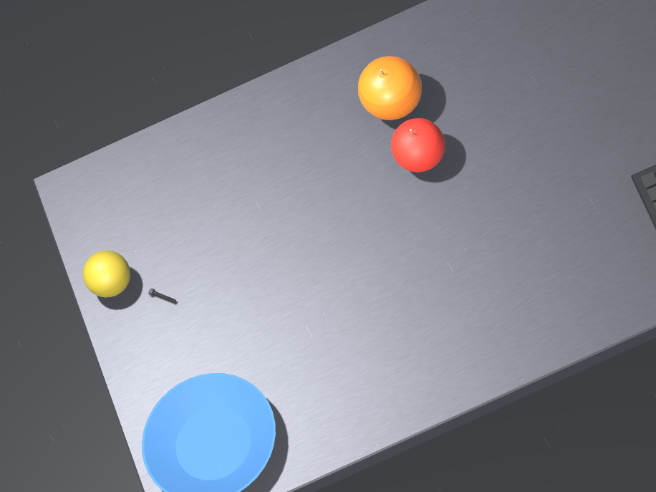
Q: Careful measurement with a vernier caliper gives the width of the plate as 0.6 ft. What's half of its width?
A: 0.3 ft
